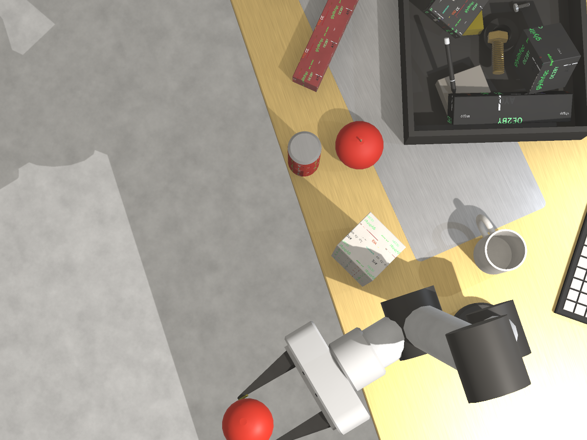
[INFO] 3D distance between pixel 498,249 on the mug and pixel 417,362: 0.2 meters
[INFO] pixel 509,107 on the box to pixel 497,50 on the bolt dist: 0.1 meters
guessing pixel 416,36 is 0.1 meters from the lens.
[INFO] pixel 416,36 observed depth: 1.8 meters
